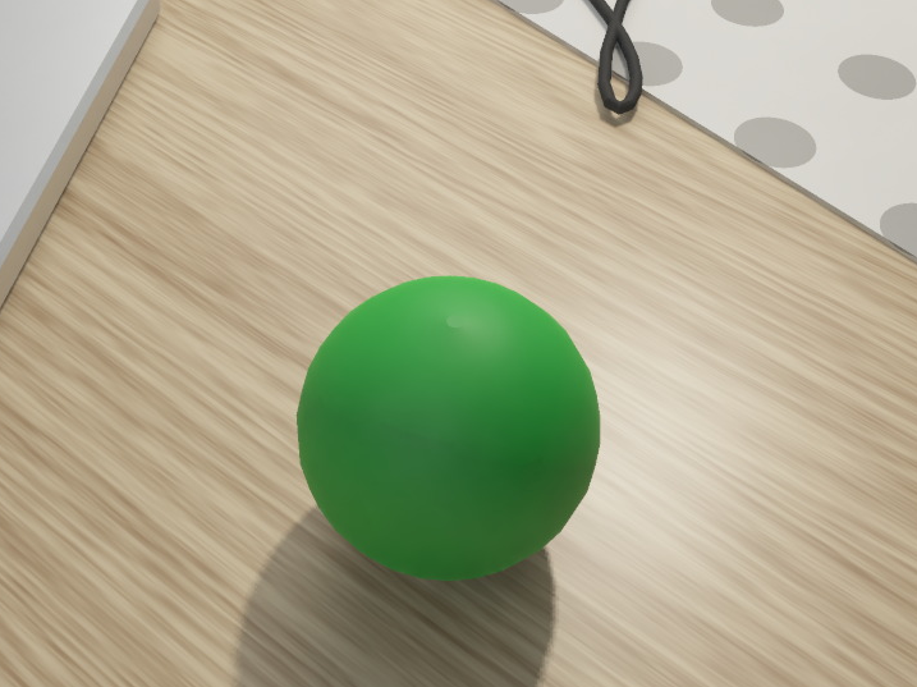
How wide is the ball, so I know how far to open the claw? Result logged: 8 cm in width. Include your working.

Actual span ~ 8.0 cm (as stated)
There's nothing to calculate: the width is 8.0 cm.
